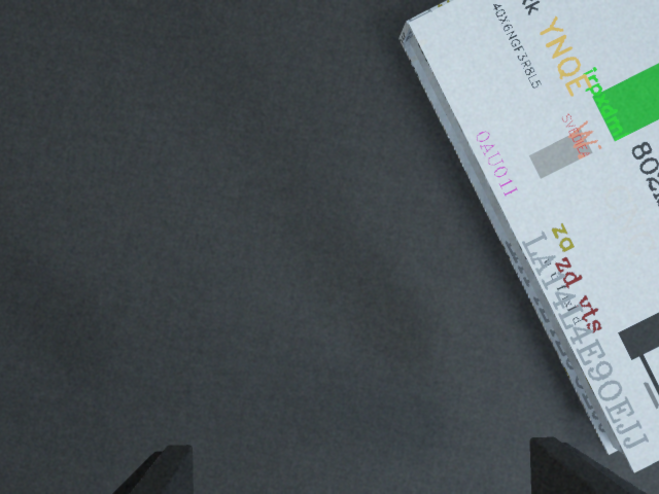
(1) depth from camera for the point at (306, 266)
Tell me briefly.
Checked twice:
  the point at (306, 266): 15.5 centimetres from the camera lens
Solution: 15.5 centimetres.
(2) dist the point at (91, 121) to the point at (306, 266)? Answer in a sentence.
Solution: It comes to 7.5 centimetres.
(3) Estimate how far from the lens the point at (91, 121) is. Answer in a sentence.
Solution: It's 15.3 centimetres away.
